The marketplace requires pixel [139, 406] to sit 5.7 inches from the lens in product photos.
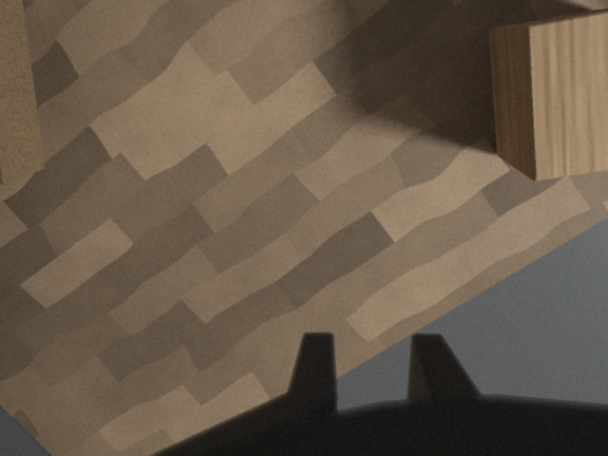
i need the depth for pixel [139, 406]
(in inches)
9.9 inches

